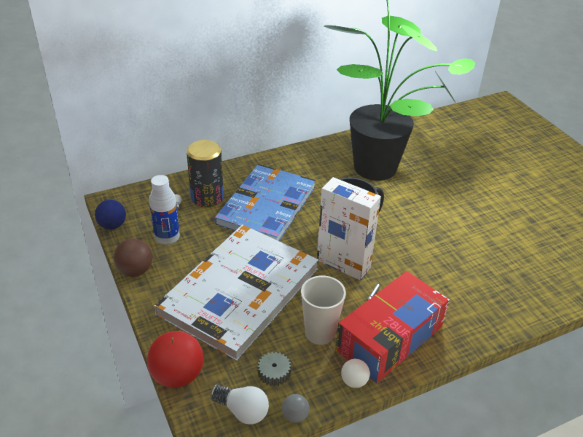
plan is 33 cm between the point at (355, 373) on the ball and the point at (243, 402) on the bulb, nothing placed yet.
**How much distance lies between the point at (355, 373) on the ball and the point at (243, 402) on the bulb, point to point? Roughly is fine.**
approximately 17 cm

